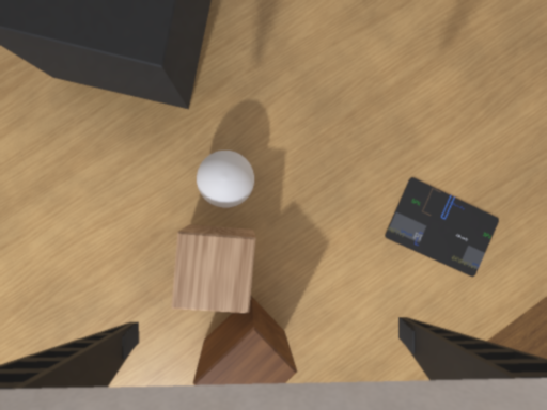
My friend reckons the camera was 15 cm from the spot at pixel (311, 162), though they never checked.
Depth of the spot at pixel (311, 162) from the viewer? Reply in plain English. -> The camera is separated from the spot at pixel (311, 162) by 25.2 cm.
